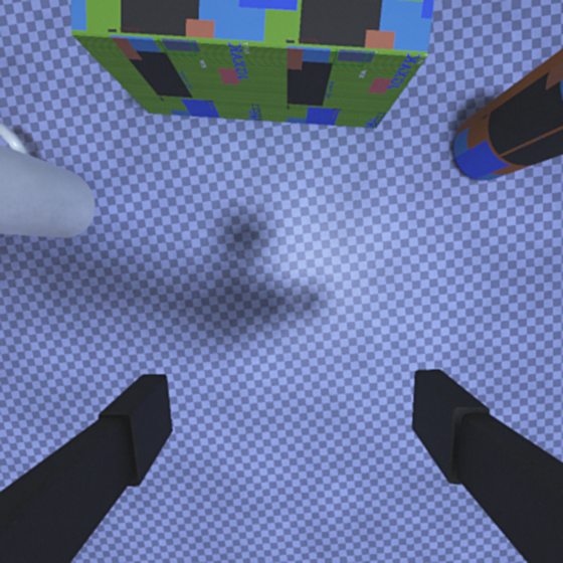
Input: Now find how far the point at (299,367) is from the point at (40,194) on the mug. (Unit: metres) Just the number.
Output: 0.285
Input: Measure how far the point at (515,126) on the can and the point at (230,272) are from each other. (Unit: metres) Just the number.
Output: 0.263
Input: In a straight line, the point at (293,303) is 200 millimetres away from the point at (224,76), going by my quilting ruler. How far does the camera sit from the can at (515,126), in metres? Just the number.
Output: 0.179
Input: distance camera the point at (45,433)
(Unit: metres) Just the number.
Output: 0.288
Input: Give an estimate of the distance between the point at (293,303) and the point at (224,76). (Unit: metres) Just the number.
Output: 0.2
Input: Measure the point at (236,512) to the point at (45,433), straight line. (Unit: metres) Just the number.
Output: 0.239
